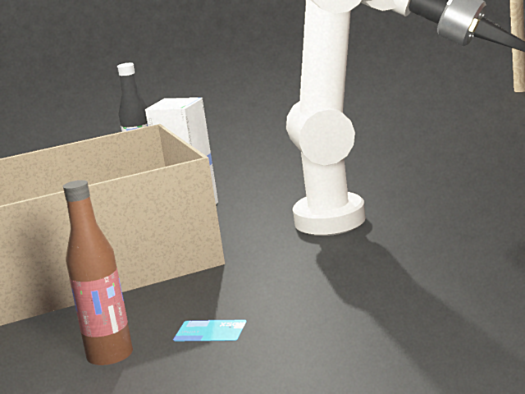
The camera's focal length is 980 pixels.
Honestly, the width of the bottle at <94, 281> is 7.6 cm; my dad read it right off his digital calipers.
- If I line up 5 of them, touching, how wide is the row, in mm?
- 380 millimeters.
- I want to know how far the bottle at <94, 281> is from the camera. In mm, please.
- 1516 millimeters.
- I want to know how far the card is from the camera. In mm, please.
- 1628 millimeters.
